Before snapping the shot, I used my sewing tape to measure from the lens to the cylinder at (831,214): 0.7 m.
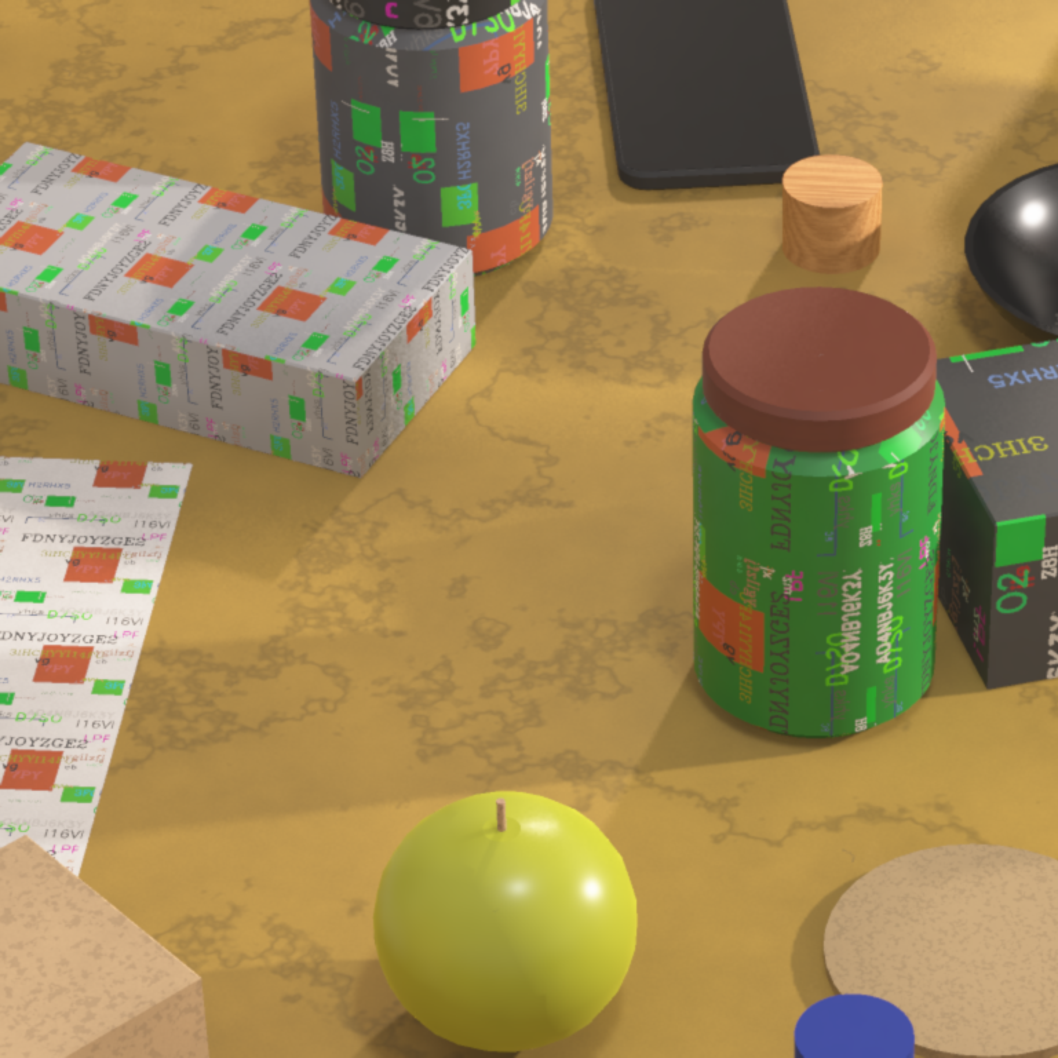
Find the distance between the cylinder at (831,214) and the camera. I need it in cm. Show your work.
Distance from the camera = 70.0 cm (from the question)
There's nothing to calculate: the depth is 70.0 cm.
